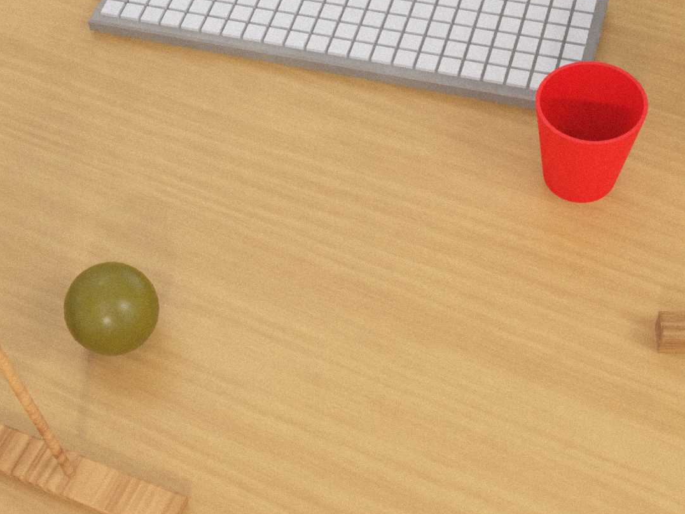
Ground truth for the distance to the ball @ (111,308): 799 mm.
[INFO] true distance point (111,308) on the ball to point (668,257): 405 mm.
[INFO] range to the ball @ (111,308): 799 mm.
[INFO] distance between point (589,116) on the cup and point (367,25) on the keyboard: 215 mm.
